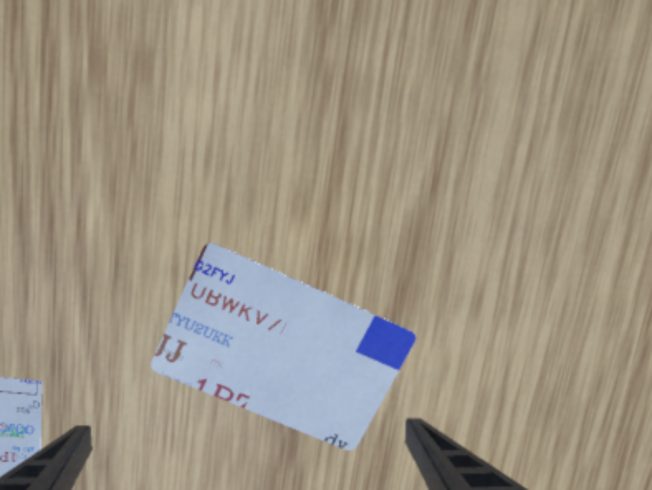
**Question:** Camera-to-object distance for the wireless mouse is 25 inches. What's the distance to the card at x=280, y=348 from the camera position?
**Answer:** 6.7 inches.

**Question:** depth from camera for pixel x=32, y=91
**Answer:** 5.4 inches.

